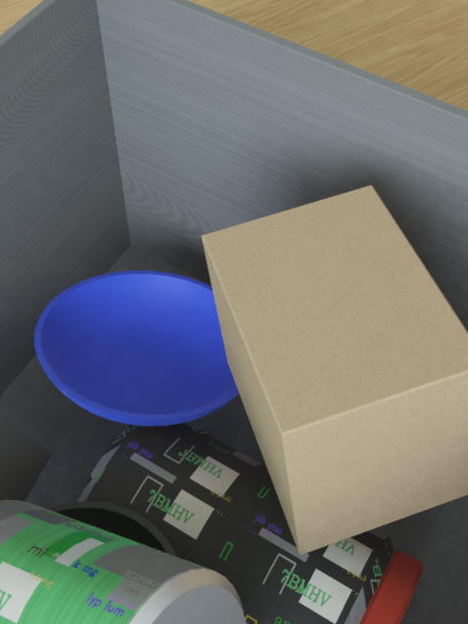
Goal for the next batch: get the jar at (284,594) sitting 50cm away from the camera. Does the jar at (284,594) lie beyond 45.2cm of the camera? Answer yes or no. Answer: no
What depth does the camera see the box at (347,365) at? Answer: about 31.2cm
